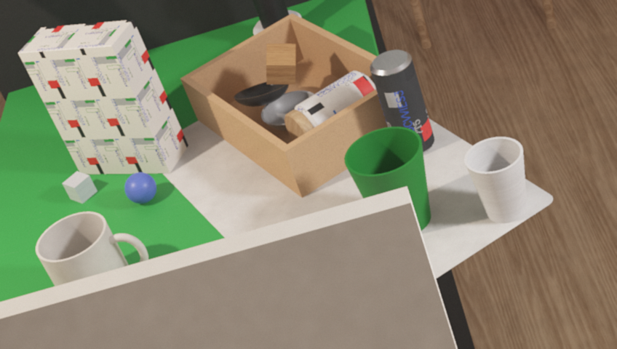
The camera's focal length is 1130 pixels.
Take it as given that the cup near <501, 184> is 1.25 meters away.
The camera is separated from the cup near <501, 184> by 1.25 meters.
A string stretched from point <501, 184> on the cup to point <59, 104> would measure 0.653 meters.
